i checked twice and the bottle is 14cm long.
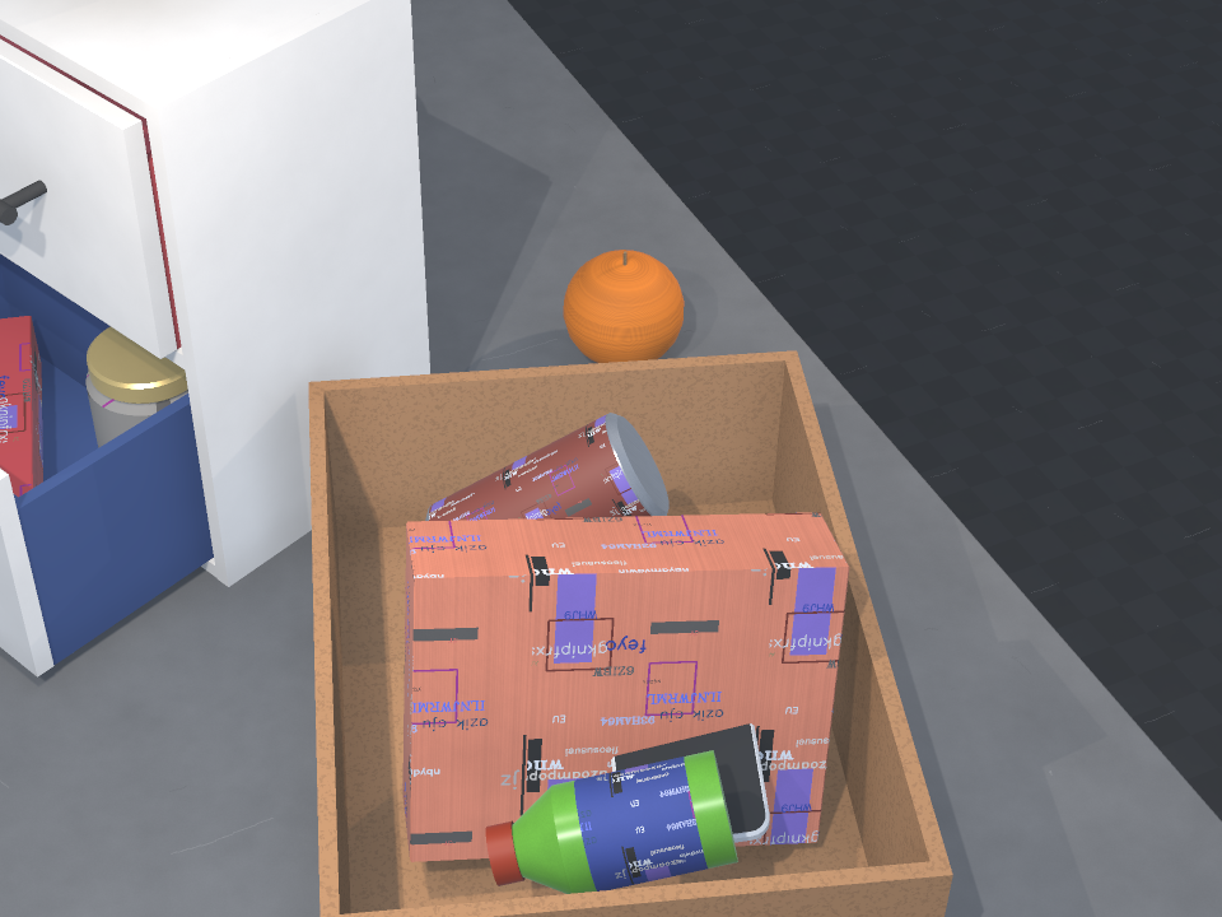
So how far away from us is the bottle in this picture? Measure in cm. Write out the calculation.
True size = 14.0 cm (given)
Edge pixels: (489, 857), (726, 806)
Size in pixels = √((726 - 489)² + (857 - 806)²) = 242 px
Focal length ≈ 2090 px
Depth = focal length × true size / size in pixels = 2090 × 14.0 / 242 = 120.9 cm
